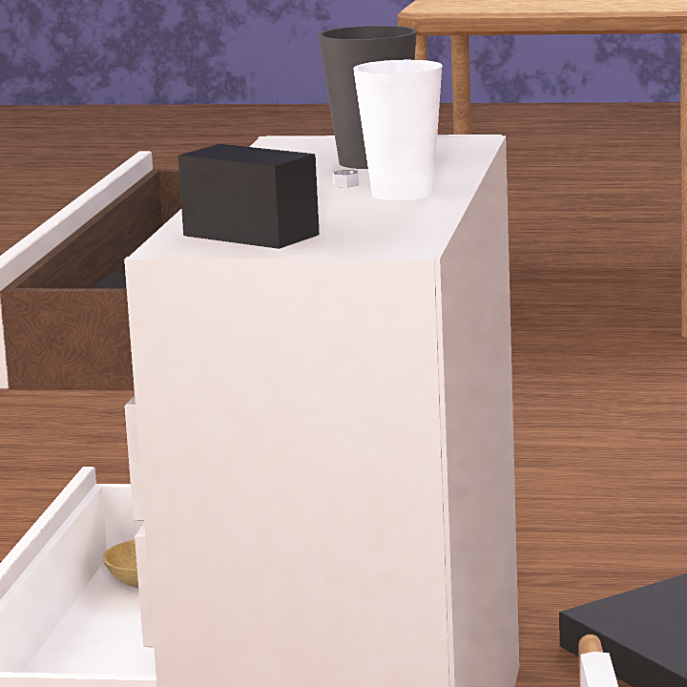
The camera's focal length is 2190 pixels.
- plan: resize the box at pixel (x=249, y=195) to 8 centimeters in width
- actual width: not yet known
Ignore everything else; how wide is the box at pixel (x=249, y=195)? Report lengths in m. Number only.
0.1

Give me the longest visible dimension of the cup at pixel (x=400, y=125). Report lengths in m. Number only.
0.11

